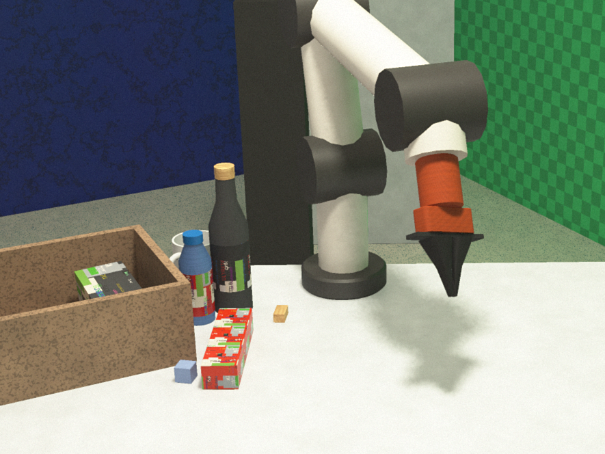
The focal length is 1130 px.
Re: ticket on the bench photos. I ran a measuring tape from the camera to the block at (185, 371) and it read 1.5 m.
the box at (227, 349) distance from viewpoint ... 1.5 m
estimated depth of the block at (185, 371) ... 1.5 m
